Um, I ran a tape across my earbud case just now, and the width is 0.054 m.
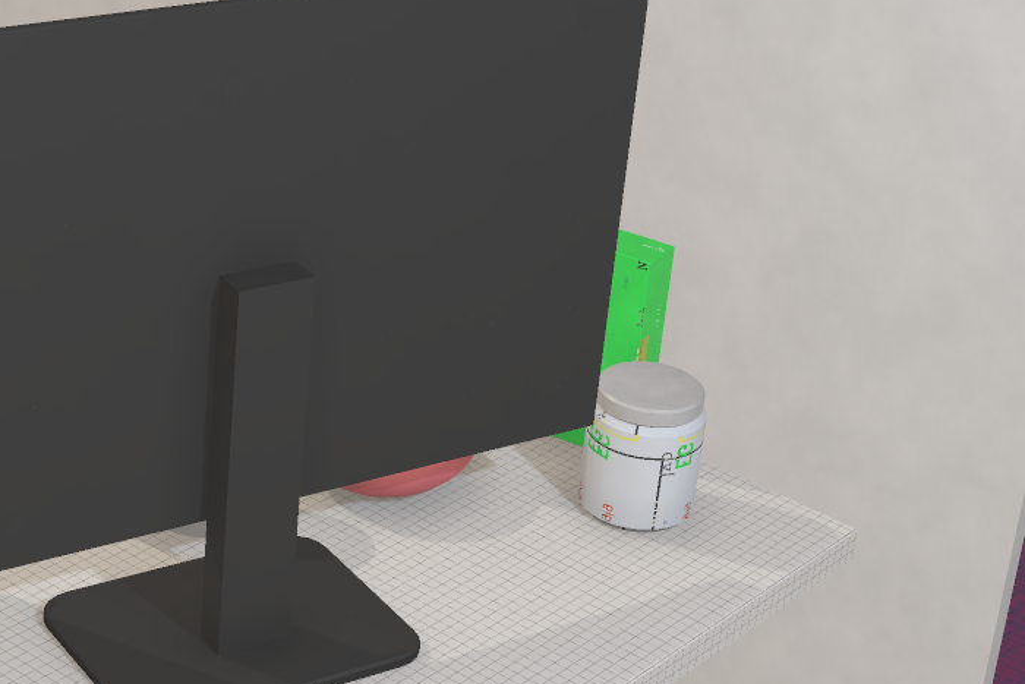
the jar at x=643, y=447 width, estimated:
0.1 m
